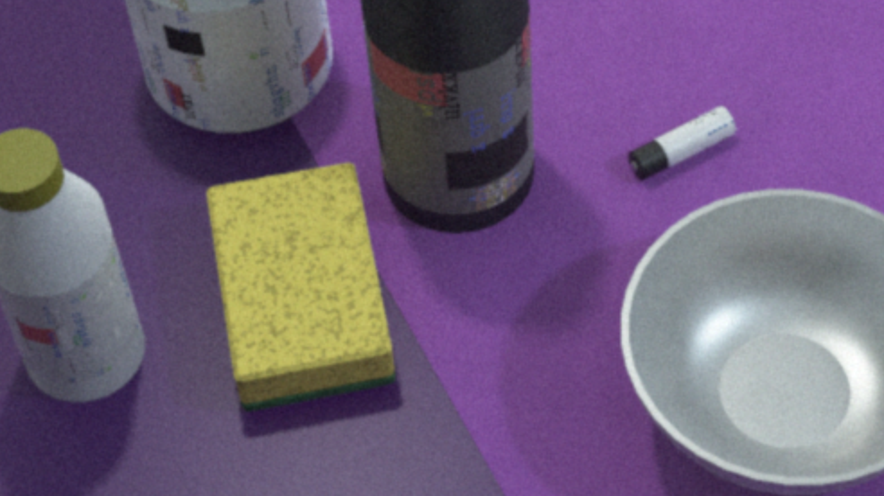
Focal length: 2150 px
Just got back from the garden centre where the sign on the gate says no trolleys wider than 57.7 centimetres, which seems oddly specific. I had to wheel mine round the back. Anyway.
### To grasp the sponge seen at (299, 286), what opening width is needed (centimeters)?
6.5 centimetres

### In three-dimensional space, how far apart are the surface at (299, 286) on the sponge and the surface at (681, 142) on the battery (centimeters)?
18.7 centimetres

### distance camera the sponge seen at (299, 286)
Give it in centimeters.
90.8 centimetres

